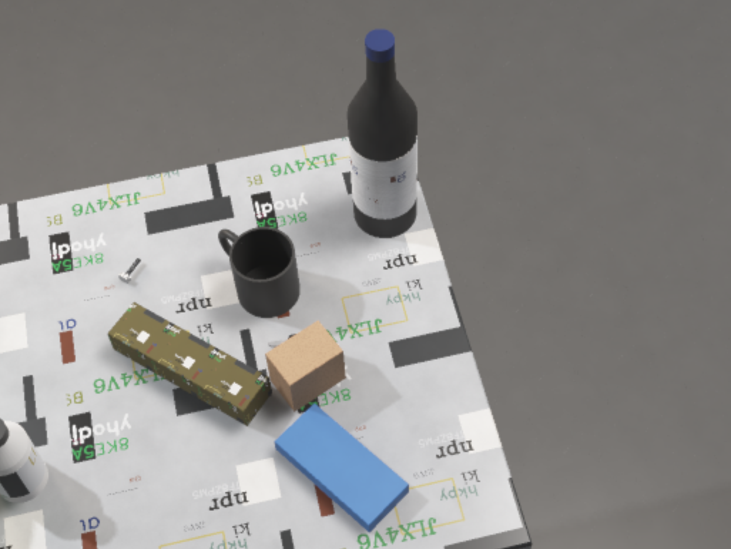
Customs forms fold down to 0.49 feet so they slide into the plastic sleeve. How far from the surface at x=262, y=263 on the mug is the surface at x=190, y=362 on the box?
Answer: Around 0.5 feet
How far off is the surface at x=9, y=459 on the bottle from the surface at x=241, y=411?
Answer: Around 0.8 feet
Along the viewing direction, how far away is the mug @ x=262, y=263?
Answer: Around 4.8 feet
